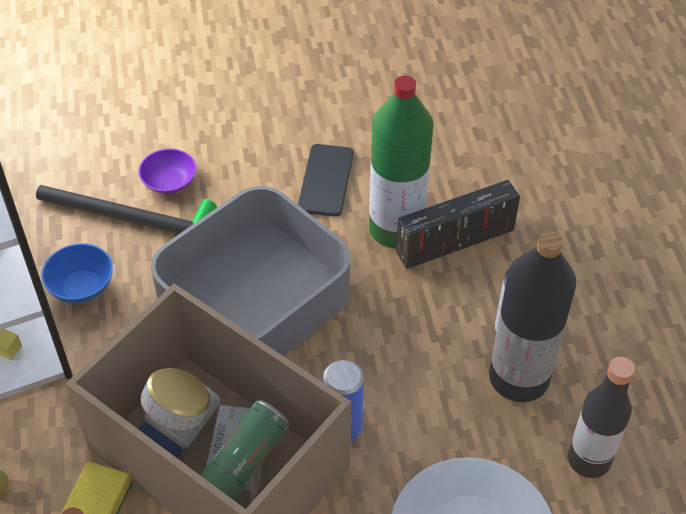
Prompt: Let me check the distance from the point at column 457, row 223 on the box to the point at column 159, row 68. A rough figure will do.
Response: approx. 65 cm

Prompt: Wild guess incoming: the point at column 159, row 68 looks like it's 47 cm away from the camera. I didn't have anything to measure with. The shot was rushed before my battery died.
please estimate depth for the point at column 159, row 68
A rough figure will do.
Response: approx. 206 cm

